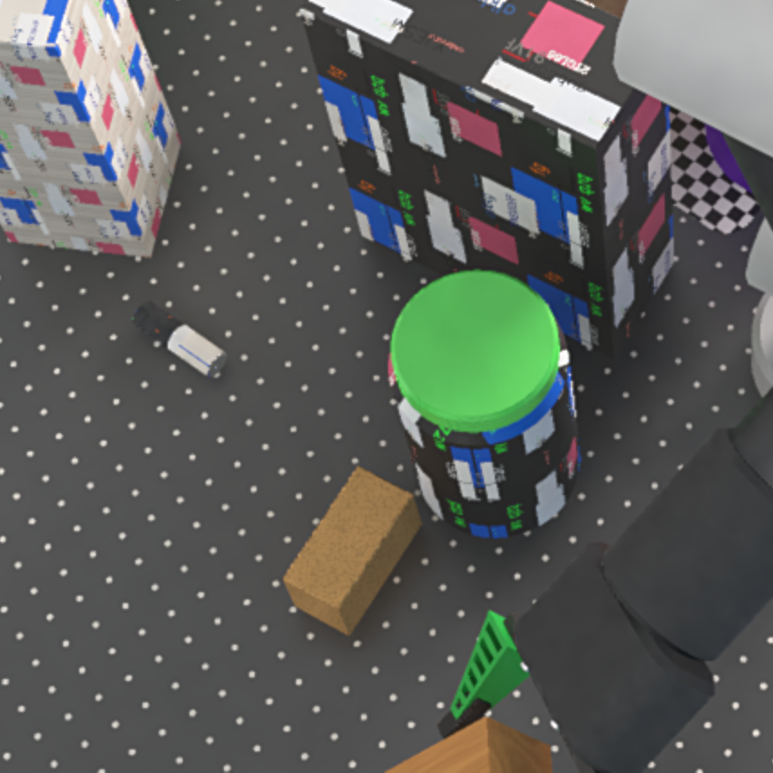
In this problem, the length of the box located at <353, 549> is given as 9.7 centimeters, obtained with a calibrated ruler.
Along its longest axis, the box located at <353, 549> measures 9.7 centimeters.
